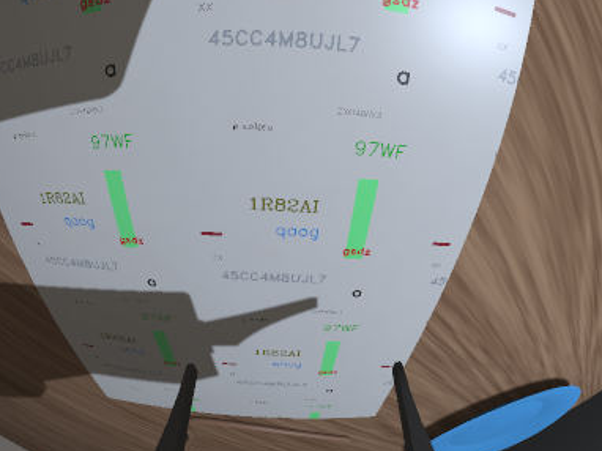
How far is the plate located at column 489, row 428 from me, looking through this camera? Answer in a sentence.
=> The z-distance from the camera to the plate located at column 489, row 428 is 0.27 m.
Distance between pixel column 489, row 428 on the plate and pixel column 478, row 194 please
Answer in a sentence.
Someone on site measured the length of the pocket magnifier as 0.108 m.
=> The segment joining pixel column 489, row 428 on the plate and pixel column 478, row 194 has a length of 0.293 m.
